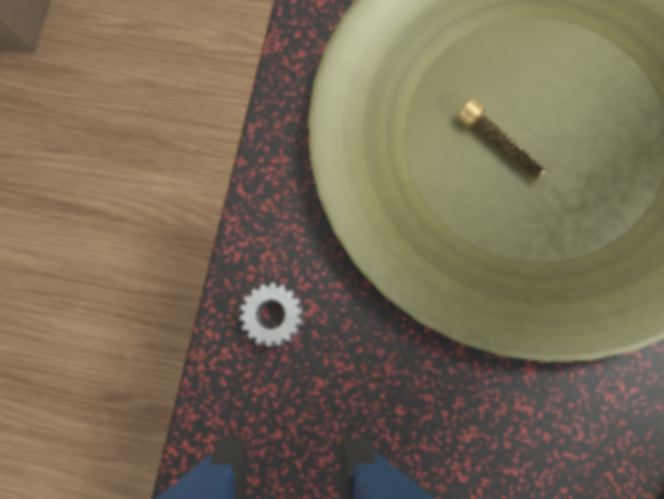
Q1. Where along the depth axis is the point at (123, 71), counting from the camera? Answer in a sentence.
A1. In camera coordinates, the point at (123, 71) has a depth of 1215 millimeters.

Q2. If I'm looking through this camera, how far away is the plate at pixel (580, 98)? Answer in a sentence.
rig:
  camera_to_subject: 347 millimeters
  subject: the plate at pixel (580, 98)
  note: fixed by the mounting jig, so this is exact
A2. In camera coordinates, the plate at pixel (580, 98) has a depth of 347 millimeters.

